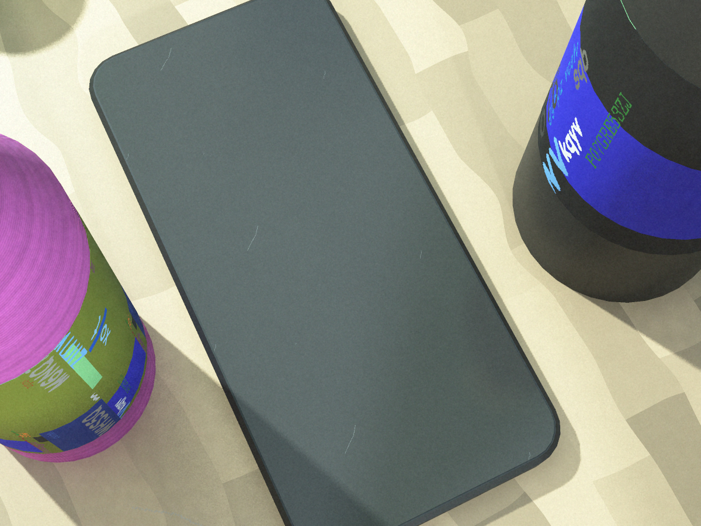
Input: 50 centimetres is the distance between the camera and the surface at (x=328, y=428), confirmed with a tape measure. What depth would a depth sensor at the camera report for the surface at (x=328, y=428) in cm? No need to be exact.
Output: 50 centimetres
